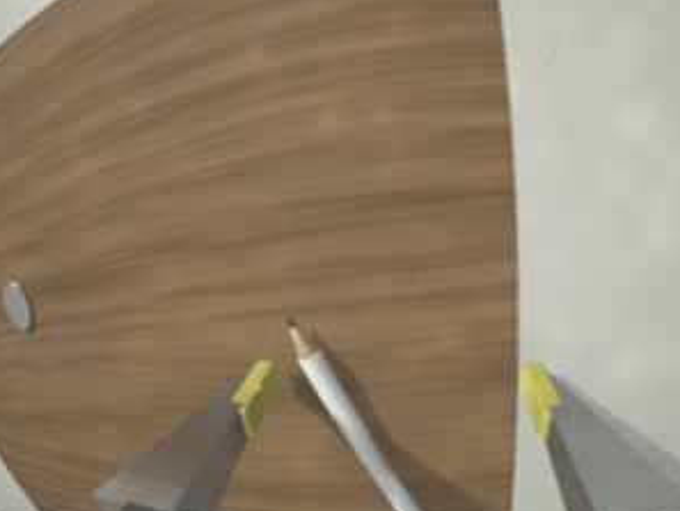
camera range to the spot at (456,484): 14 cm
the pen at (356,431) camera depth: 14 cm
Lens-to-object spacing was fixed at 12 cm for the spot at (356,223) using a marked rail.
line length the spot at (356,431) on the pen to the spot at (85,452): 17 cm
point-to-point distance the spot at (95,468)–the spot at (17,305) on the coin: 10 cm
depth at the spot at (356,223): 12 cm
